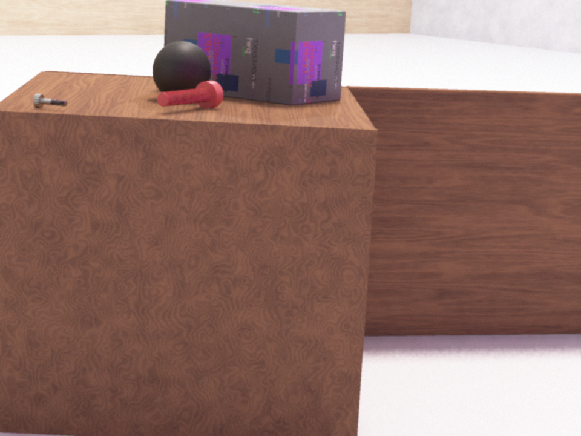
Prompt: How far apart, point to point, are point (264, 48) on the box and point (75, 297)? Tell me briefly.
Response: Somewhere around 24.3 centimeters.

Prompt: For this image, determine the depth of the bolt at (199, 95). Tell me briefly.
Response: The camera is 107.1 centimeters from the bolt at (199, 95).

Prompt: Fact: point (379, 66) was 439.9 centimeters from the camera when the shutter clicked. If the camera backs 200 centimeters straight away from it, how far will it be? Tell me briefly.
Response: It works out to 639.9 centimeters.

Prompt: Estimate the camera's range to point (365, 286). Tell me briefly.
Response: That's 111.1 centimeters.

